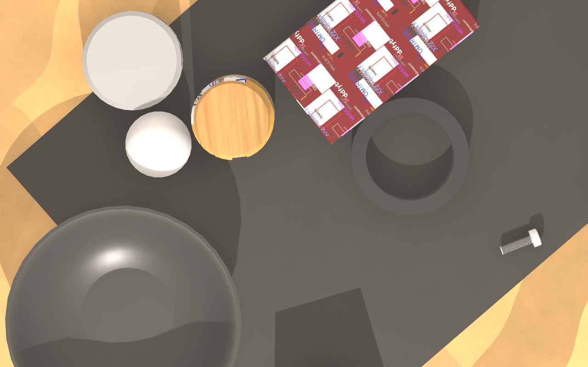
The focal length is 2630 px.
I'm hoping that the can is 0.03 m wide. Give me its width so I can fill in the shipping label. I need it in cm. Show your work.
Depth ≈ 224.5 cm
Endpoints: (88, 82), (177, 37)
Size in the image = √((177 - 88)² + (82 - 37)²) = 100 px
Real size = depth × size in the image / focal length = 224.5 × 100 / 2630 = 8.5 cm
